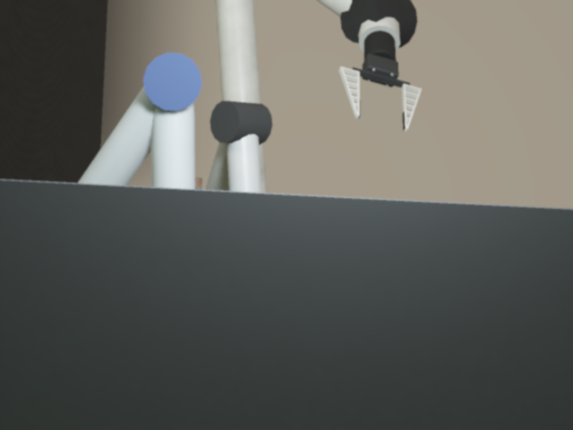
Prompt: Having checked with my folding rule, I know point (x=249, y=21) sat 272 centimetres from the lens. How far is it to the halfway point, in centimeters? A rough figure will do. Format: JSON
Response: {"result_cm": 136}

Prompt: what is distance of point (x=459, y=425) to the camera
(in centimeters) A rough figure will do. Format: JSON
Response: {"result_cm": 145}

